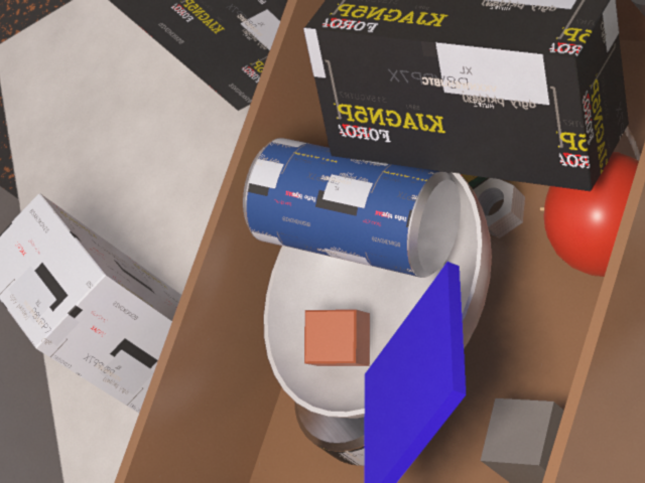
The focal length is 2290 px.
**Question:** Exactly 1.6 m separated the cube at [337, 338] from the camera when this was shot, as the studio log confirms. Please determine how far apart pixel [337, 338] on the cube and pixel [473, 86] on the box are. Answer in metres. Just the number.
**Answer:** 0.22

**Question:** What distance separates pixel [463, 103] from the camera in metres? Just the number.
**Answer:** 1.51

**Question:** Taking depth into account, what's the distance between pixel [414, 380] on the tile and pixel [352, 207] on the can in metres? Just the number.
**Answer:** 0.15

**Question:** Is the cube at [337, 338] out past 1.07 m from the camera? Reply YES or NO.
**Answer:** YES

